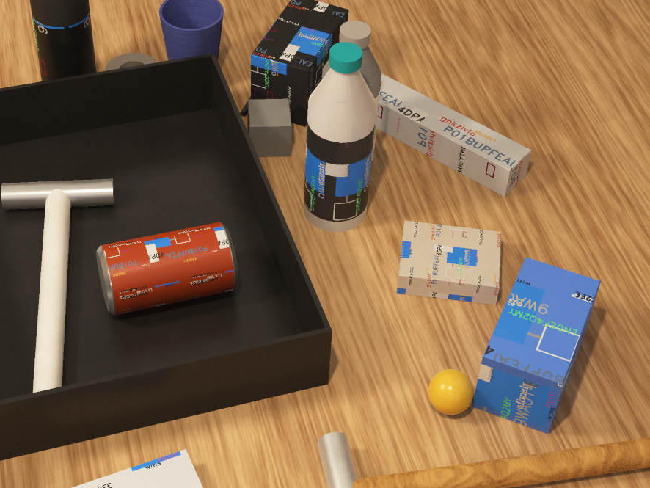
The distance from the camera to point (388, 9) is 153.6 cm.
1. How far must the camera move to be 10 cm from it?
143.6 cm
